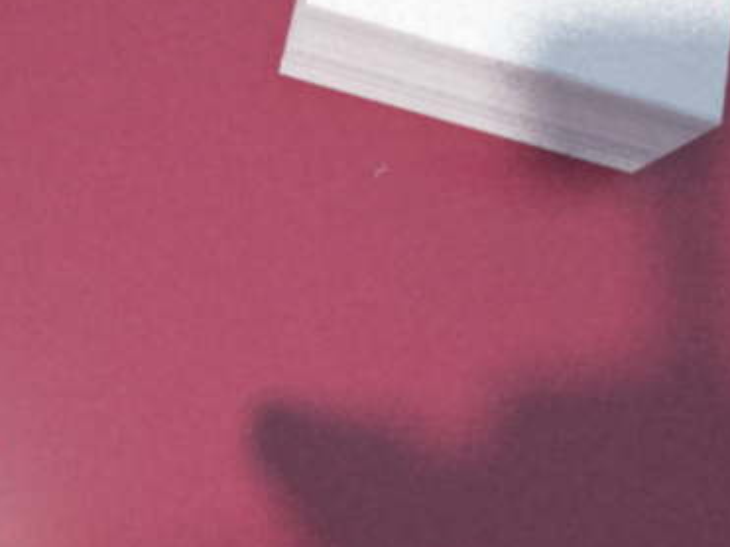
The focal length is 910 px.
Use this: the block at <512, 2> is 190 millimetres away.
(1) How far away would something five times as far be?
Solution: It works out to 950 millimetres.
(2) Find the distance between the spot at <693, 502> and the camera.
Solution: 221 millimetres.
